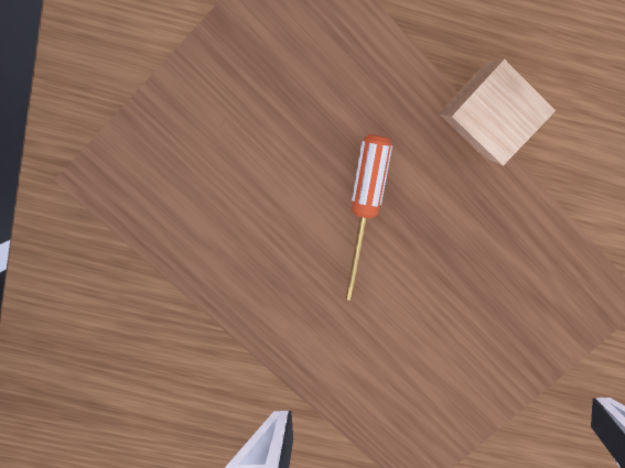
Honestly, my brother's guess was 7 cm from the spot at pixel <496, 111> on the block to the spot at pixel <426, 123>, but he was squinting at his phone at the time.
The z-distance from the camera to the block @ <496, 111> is 35 cm.
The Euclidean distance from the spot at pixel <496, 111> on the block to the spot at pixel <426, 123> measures 6 cm.
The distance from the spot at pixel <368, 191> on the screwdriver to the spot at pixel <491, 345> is 16 cm.
